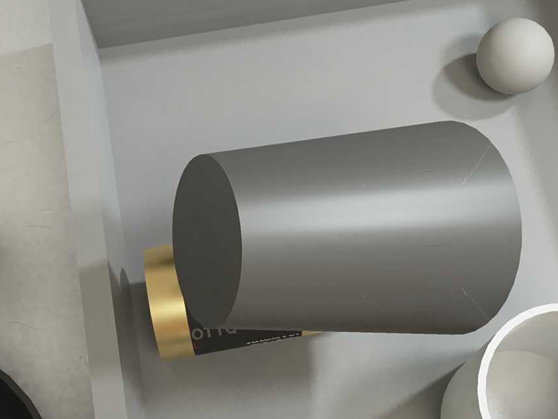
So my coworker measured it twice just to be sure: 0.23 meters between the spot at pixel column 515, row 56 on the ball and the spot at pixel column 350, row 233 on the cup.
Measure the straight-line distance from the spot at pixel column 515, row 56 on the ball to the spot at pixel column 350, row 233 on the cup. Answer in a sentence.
It's 0.23 meters, as stated.

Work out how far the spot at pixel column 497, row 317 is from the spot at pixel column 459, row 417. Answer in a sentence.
It comes to 0.089 meters.

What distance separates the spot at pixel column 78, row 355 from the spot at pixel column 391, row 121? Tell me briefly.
Straight line: 0.24 meters.

